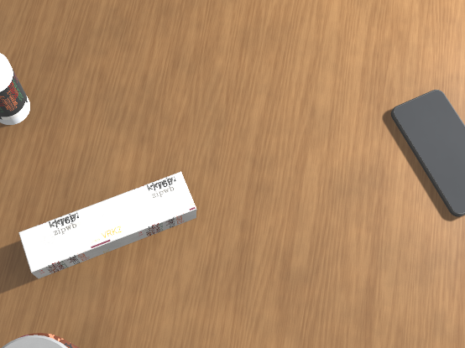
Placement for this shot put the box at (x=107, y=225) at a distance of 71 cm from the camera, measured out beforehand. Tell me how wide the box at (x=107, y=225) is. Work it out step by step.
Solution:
Depth ≈ 71.0 cm, as given
Edges: (99, 202), (116, 247)
Apparent size = sqrt((116 - 99)^2 + (247 - 202)^2) = 48 px
Focal length ≈ 680 px
Actual size = depth * apparent size / focal length = 71.0 * 48 / 680 = 5.0 cm
